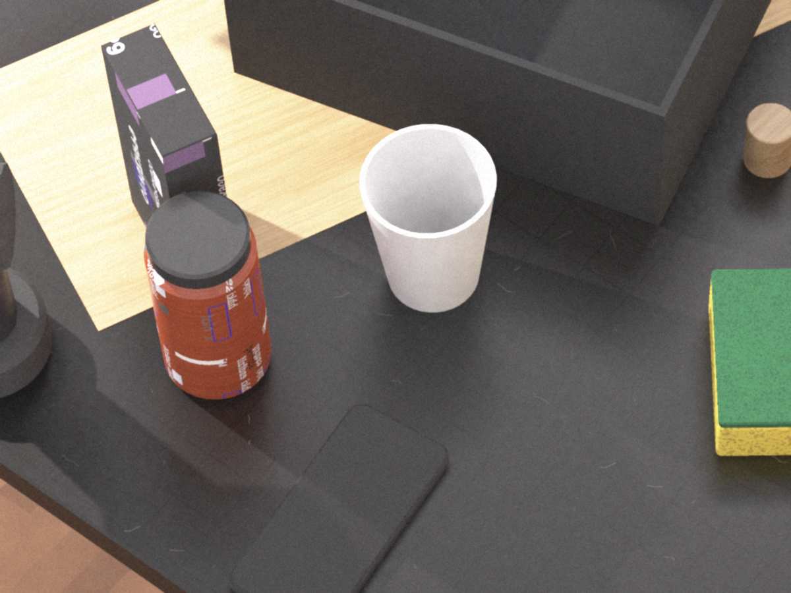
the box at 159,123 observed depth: 1.89 m
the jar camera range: 1.88 m
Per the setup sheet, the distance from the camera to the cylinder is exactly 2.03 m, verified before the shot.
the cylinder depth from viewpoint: 2.03 m
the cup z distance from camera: 2.02 m
